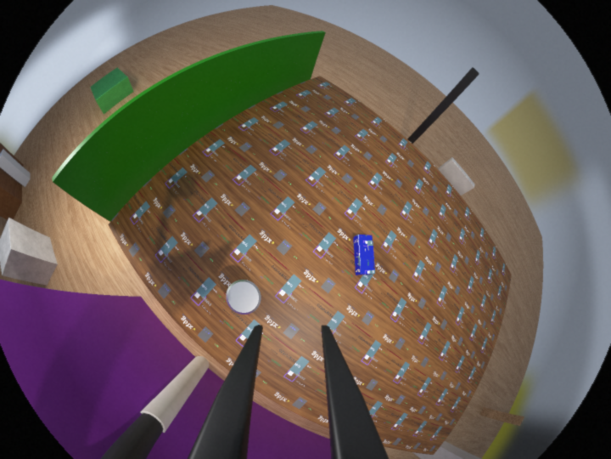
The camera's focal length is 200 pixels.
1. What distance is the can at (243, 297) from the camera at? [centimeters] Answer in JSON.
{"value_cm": 34.5}
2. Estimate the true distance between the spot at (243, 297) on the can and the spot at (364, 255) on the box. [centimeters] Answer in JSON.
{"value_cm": 32.9}
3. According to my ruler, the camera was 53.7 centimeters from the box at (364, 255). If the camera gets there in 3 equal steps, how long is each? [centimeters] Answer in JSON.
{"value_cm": 17.9}
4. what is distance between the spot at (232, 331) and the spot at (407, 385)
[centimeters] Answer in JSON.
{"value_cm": 58.2}
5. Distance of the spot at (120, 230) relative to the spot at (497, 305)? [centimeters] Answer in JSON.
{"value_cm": 162.2}
